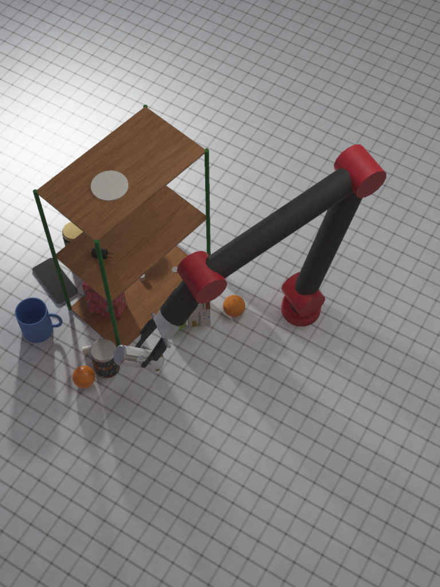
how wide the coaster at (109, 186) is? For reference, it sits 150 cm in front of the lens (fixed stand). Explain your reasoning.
Distance ~ 150.0 cm (as stated)
Edges: (90, 186), (128, 186)
Apparent size = 128 - 90 = 38 px
Focal length ~ 870 px
Real size = distance * apparent size / focal length = 150.0 * 38 / 870 = 6.6 cm
